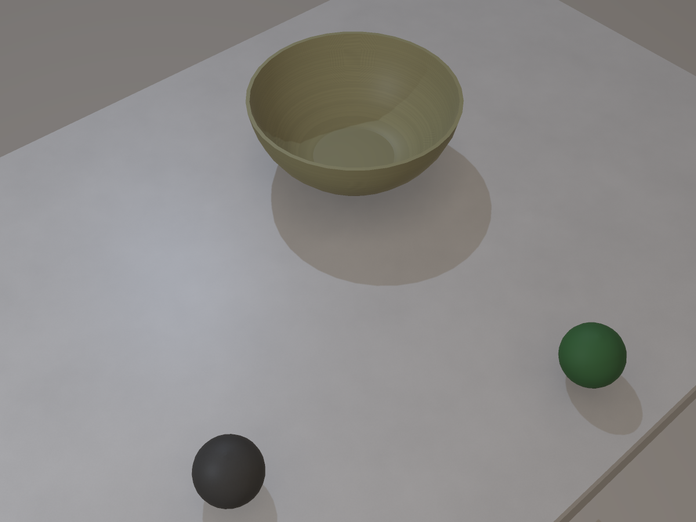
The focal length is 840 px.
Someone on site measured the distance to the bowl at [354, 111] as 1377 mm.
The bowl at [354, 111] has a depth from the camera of 1377 mm.
